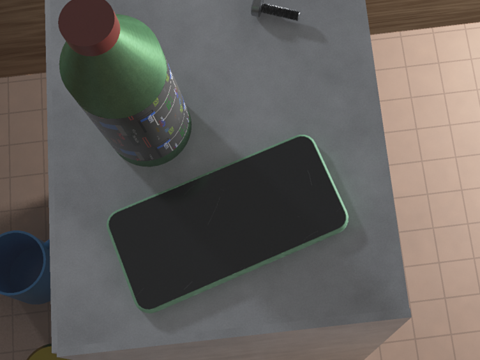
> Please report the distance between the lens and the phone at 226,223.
576 mm
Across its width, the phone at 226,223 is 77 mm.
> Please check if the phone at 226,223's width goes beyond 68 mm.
yes
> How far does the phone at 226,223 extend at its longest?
159 mm
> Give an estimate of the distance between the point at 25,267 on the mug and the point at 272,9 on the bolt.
719 mm
